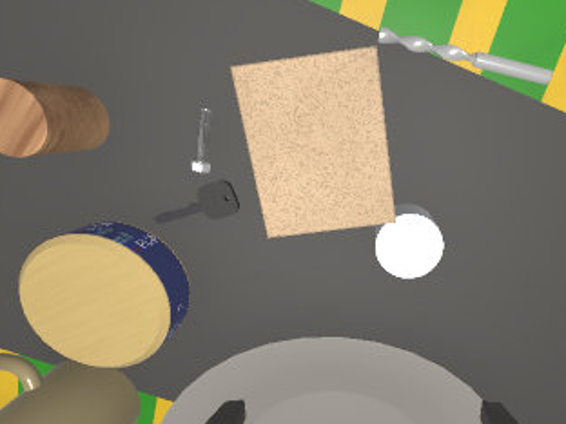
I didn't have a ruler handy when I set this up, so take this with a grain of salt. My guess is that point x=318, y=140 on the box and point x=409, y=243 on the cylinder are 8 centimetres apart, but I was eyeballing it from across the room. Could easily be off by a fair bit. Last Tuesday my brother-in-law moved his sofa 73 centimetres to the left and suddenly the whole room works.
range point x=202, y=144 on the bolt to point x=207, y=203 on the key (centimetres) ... 3
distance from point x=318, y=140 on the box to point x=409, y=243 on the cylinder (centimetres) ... 7
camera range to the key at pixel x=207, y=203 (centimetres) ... 25
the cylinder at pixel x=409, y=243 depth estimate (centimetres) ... 20
